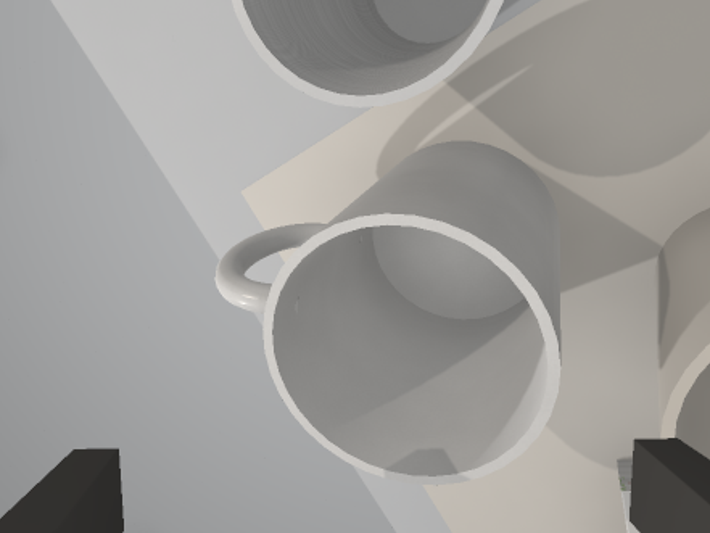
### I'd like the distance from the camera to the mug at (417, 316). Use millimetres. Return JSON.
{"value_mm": 272}

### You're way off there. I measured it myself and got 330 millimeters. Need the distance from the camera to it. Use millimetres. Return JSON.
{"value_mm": 330}

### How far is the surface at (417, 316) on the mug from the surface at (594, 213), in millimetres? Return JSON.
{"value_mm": 102}

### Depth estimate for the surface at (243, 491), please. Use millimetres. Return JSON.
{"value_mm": 1923}

